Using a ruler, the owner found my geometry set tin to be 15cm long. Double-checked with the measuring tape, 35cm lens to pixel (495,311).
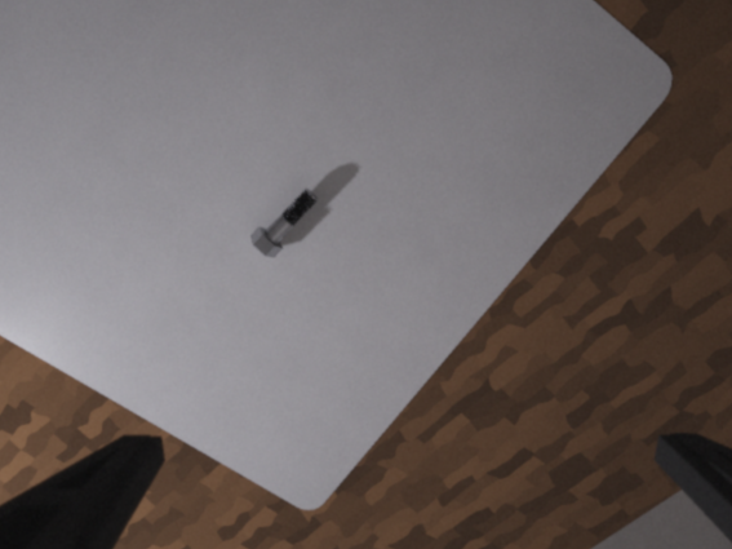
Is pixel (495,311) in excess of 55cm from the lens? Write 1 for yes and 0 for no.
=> 0
